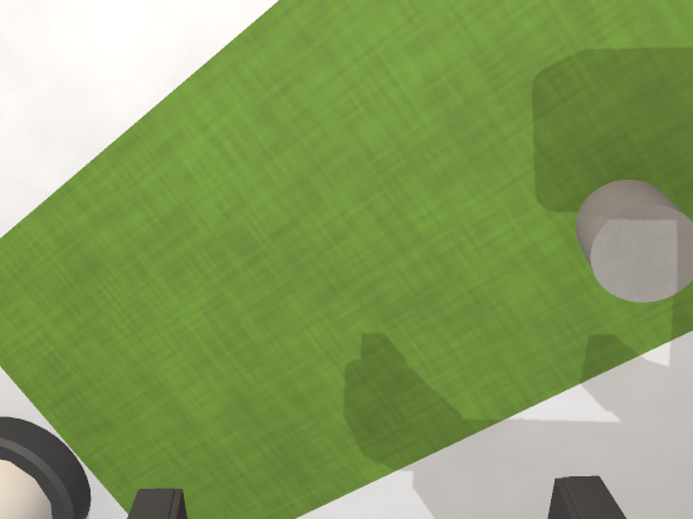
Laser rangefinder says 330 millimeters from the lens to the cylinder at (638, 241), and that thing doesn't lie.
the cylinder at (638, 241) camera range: 330 millimeters
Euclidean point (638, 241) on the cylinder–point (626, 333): 88 millimeters
